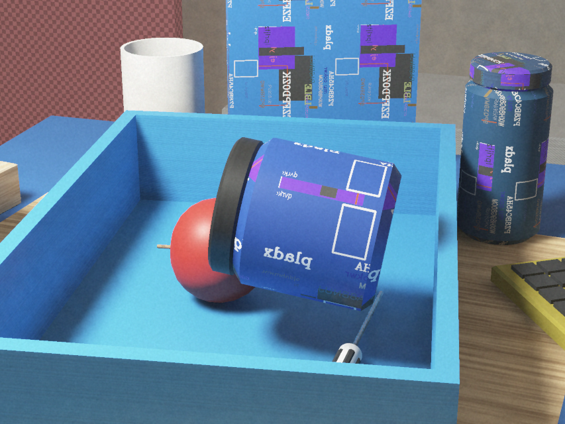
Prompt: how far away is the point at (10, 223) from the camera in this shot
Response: 83.6cm

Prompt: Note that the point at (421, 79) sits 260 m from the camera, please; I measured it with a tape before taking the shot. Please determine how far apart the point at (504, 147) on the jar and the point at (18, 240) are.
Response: 34.7cm

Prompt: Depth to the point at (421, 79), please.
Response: I think there's been a mix-up: it looks like 263.4cm, not 260 m.

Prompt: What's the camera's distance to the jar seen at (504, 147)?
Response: 76.4cm

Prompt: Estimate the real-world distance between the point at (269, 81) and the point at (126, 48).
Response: 12.9cm

